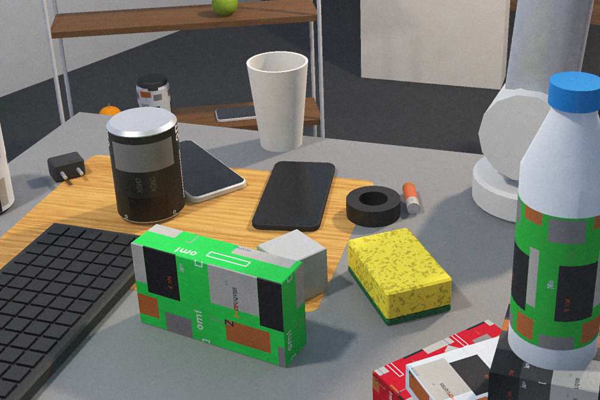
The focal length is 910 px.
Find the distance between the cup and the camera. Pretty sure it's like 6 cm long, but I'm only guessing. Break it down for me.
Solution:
True span ≈ 12.8 cm
Endpoints: (277, 51), (277, 151)
Span in the image = 151 - 51 = 100 px
Distance from the camera = focal length × true span / span in the image = 910 × 12.8 / 100 = 116.5 cm
